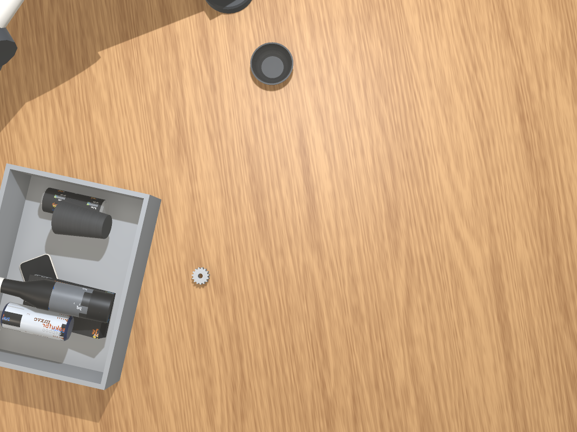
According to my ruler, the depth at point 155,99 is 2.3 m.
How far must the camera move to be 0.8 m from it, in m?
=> 1.5
